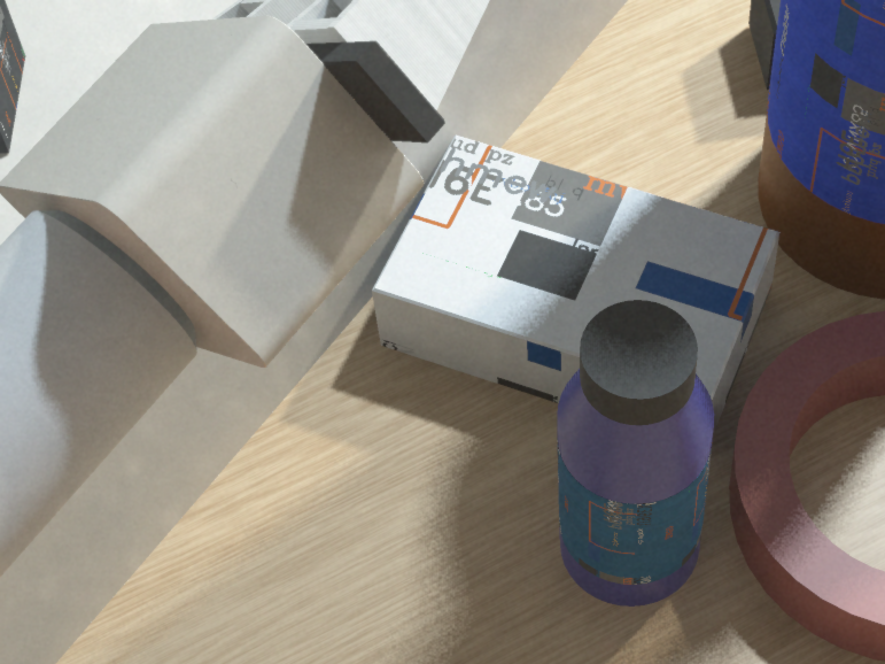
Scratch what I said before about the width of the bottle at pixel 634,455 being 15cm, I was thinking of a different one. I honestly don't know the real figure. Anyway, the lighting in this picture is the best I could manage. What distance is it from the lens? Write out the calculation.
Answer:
Real span ≈ 4.1 cm
Endpoints: (558, 453), (709, 453)
Apparent span = 709 − 558 = 151 px
Focal length ≈ 1880 px
Depth = focal length × real span / apparent span = 1880 × 4.1 / 151 = 51.0 cm
